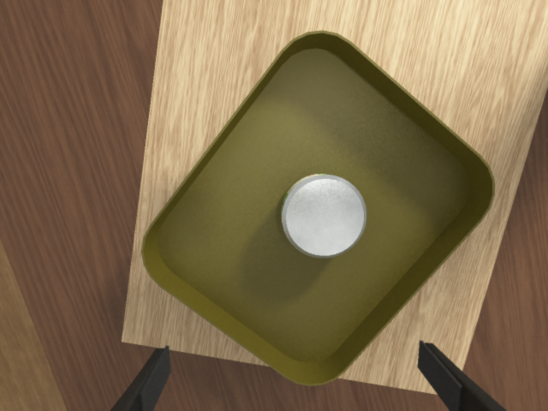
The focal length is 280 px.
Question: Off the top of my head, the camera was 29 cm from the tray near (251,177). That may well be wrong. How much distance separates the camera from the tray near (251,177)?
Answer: 31 cm

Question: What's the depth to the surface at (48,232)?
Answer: 32.2 cm

